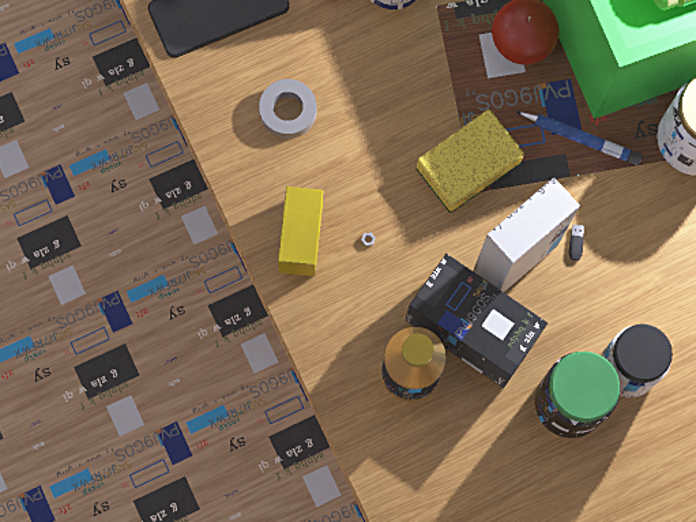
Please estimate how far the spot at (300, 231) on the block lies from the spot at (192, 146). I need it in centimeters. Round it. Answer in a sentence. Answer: The direct distance between the spot at (300, 231) on the block and the spot at (192, 146) works out to 16 centimeters.
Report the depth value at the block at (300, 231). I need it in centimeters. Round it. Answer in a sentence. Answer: The camera sees the block at (300, 231) at a depth of 186 centimeters.
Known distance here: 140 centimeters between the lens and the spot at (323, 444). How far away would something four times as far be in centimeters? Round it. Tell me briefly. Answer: It works out to 560 centimeters.
